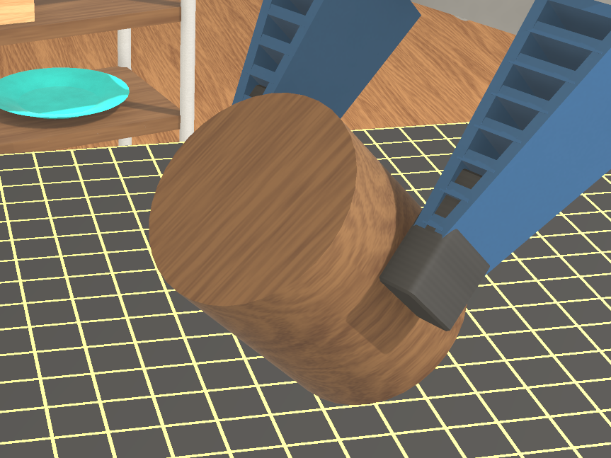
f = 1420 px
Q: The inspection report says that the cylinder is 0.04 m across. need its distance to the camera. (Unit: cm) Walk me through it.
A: True size ≈ 4.0 cm, as given
Edges: (228, 329), (393, 177)
Apparent size = √((393 - 228)² + (329 - 177)²) = 224 px
Distance from the camera = focal length · true size / apparent size = 1420 · 4.0 / 224 = 25.4 cm
